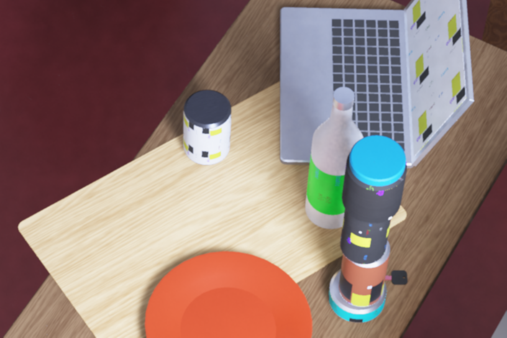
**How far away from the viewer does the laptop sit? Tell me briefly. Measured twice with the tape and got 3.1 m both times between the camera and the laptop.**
3.1 m, as you mentioned.

